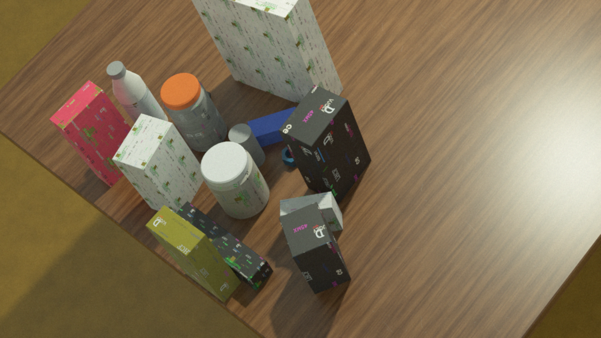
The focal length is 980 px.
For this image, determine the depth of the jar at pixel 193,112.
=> 1.61 m
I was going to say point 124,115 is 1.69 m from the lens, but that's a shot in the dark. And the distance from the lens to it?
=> 1.81 m
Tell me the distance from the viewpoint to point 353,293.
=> 1.5 m
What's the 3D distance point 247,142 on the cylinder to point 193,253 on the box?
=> 0.26 m
